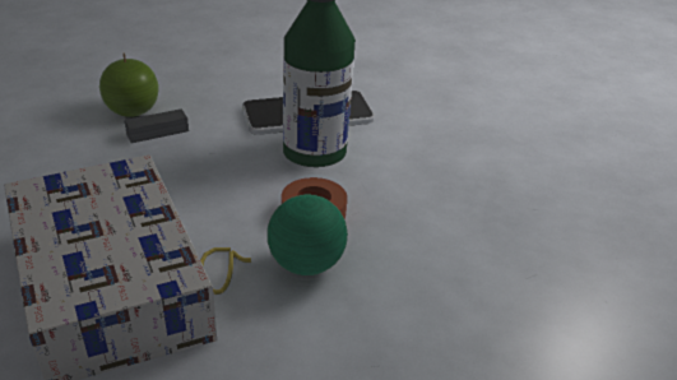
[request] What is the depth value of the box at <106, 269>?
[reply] About 494 millimeters.
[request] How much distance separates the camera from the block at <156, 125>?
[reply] About 732 millimeters.
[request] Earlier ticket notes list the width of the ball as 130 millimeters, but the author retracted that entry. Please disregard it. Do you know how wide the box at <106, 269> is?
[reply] About 126 millimeters.
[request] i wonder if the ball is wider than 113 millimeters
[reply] No.
